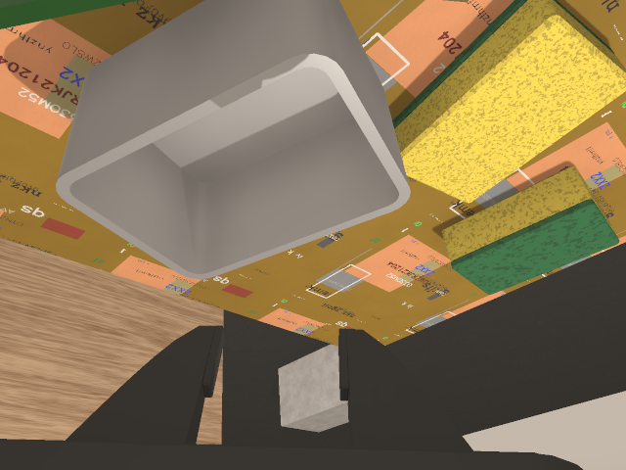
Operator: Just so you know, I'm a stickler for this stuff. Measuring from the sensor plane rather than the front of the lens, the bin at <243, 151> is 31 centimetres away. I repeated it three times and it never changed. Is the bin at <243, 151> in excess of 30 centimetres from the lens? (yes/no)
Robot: yes
